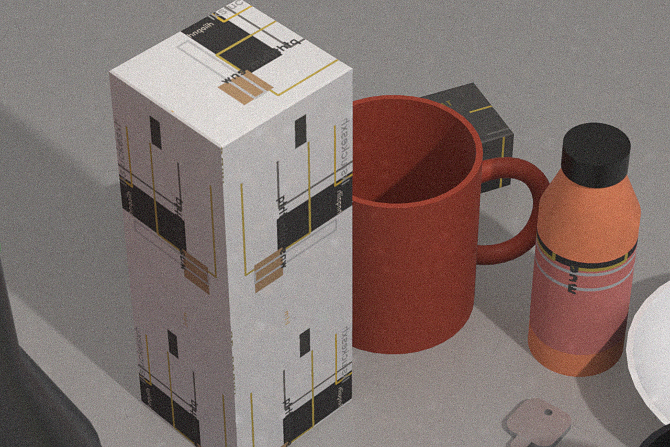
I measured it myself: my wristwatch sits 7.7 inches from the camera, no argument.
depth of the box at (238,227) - 32.2 inches
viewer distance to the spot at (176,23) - 46.2 inches
